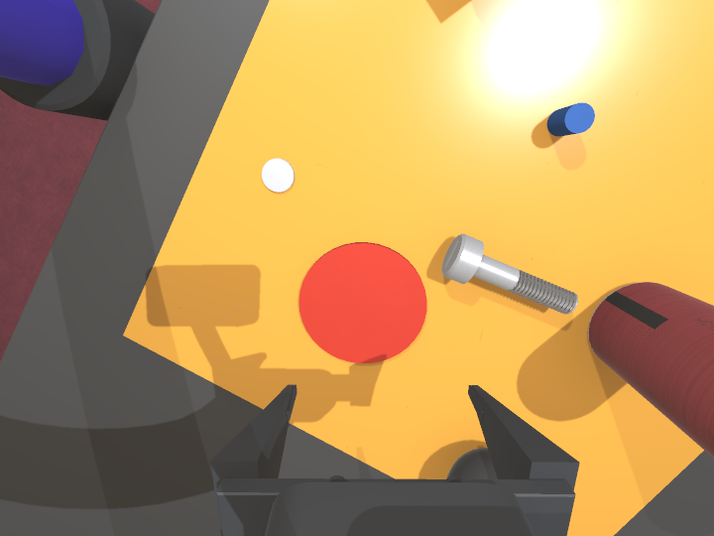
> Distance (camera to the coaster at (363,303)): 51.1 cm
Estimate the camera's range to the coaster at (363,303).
51.1 cm
